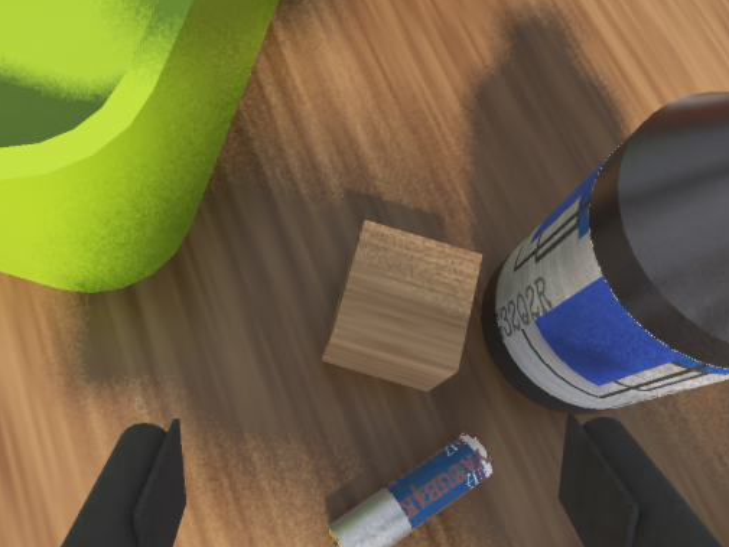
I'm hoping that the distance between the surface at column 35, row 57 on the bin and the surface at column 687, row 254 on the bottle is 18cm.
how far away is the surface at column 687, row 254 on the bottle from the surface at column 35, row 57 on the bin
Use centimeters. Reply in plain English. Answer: The straight-line distance between the surface at column 35, row 57 on the bin and the surface at column 687, row 254 on the bottle is 21.6cm.
